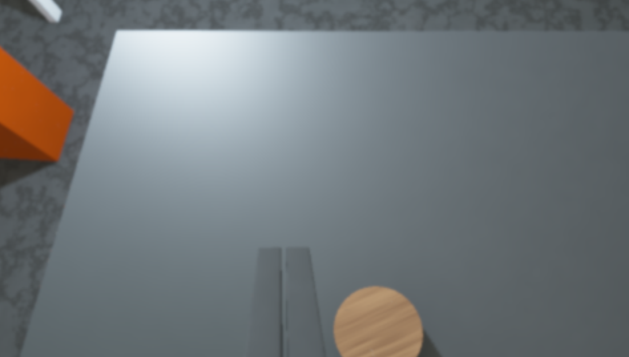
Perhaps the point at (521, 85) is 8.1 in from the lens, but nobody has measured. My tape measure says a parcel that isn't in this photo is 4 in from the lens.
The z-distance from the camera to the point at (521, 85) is 16.2 in.
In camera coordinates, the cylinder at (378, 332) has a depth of 13.1 in.
